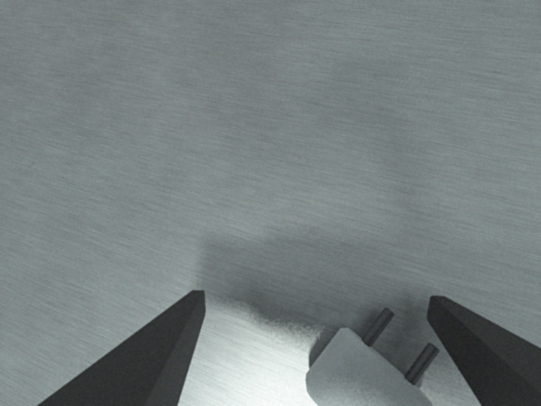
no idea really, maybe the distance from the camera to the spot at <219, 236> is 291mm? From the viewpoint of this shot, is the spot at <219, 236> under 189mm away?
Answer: Yes.
